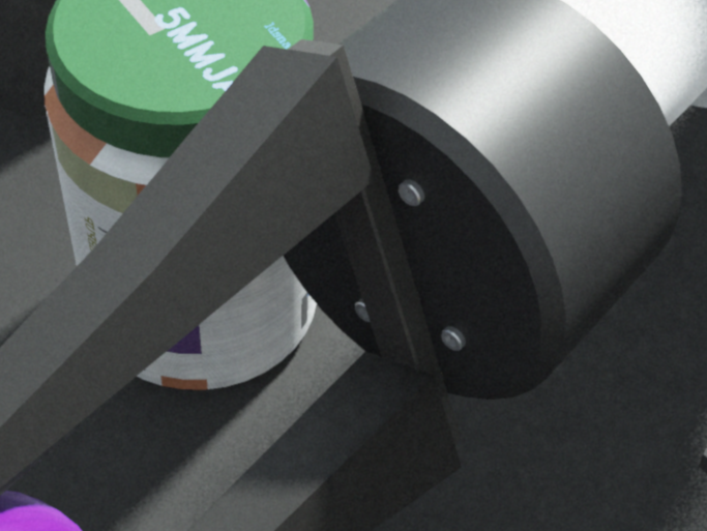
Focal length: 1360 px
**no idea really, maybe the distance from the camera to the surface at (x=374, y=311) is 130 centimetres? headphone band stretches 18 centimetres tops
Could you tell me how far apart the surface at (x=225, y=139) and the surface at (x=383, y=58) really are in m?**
0.037

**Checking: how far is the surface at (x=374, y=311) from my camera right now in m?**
0.264

